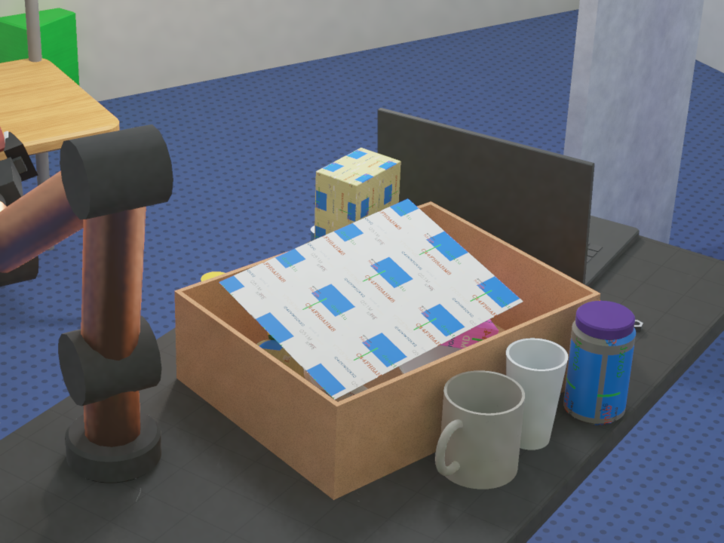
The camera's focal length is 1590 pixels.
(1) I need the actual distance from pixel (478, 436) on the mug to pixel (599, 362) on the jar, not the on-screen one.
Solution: ~0.19 metres
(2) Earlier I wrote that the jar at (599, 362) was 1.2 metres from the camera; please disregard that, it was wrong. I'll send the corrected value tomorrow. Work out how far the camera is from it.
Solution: ~1.8 metres
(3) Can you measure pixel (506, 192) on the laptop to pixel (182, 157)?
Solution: ~2.13 metres
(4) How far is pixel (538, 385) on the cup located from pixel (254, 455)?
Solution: ~0.32 metres
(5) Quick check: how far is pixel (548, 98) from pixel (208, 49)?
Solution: ~0.98 metres
